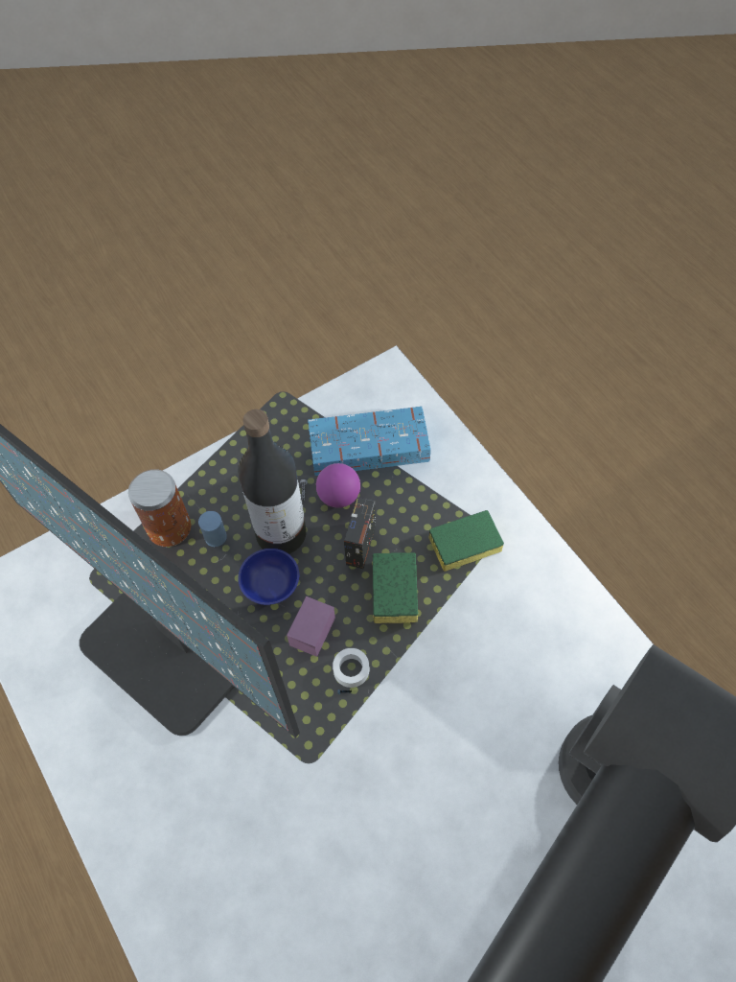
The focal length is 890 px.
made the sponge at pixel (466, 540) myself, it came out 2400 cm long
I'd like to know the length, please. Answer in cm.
Roughly 9.7 cm. The 2400 cm figure must have the wrong number or unit.
